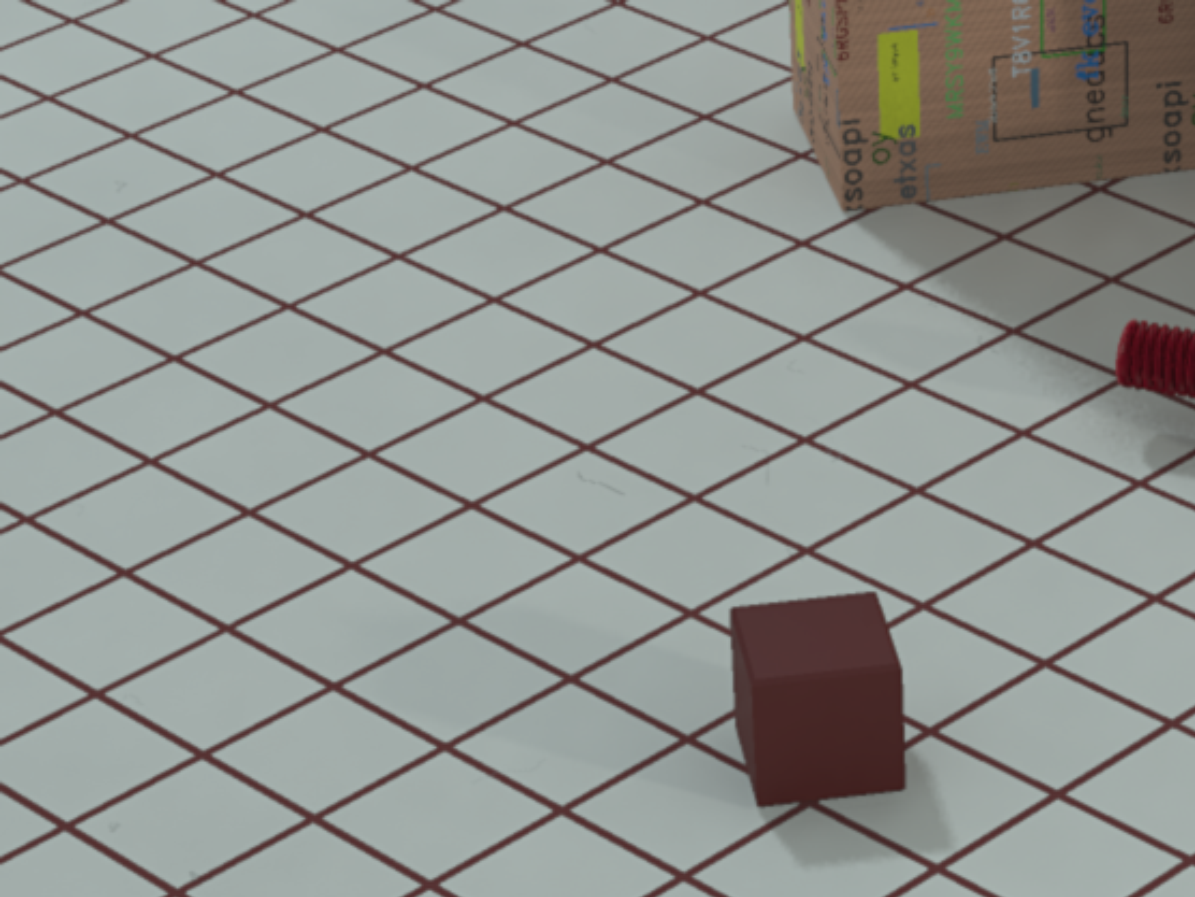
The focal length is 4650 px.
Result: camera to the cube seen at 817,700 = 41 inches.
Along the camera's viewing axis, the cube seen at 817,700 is 41 inches out.
